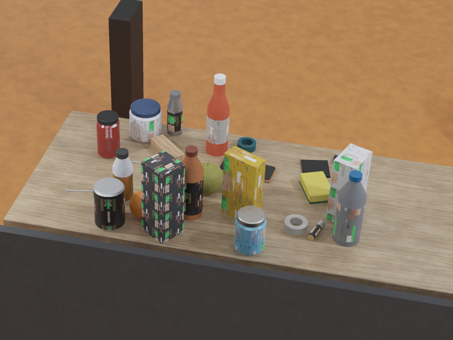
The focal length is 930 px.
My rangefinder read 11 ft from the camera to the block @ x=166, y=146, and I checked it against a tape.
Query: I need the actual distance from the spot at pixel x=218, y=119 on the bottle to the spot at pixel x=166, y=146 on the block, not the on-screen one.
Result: Roughly 0.7 ft
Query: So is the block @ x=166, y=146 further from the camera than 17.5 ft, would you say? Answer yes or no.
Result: No
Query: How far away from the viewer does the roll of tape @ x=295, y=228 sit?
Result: Roughly 9.9 ft
